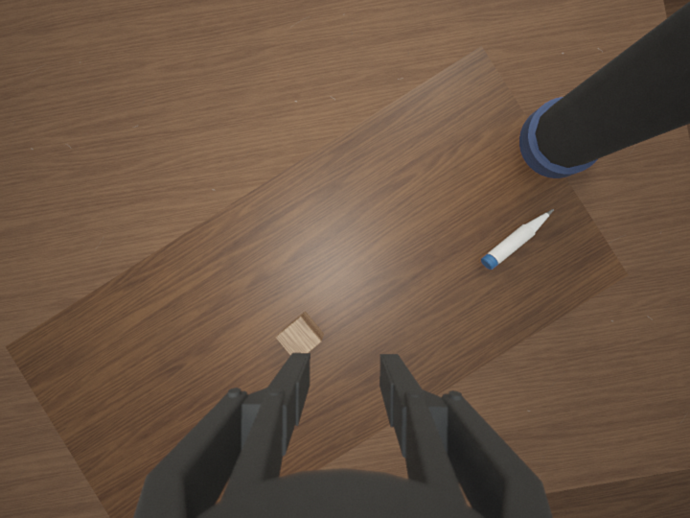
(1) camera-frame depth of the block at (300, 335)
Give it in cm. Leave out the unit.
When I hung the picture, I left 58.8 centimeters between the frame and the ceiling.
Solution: 30.8
